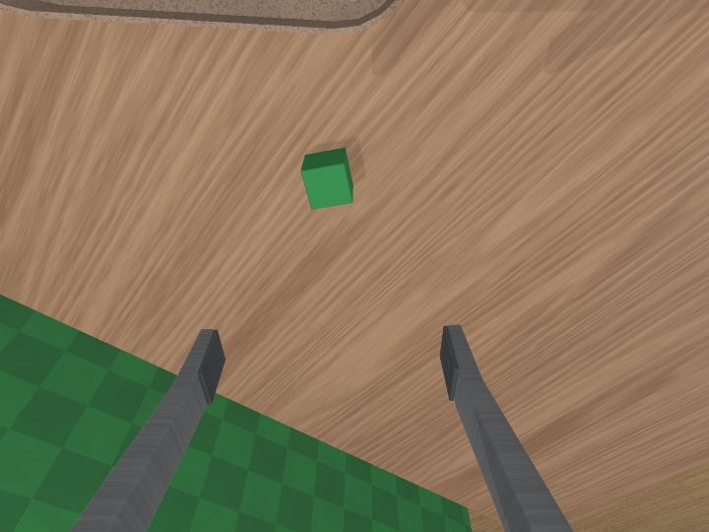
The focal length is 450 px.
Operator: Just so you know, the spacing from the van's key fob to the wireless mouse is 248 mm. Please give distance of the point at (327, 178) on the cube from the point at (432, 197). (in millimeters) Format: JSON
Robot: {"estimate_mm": 85}
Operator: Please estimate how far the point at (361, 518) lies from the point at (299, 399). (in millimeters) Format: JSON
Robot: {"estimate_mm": 272}
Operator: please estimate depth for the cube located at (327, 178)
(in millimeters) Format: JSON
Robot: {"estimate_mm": 291}
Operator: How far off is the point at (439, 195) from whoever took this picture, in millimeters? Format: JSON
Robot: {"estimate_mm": 329}
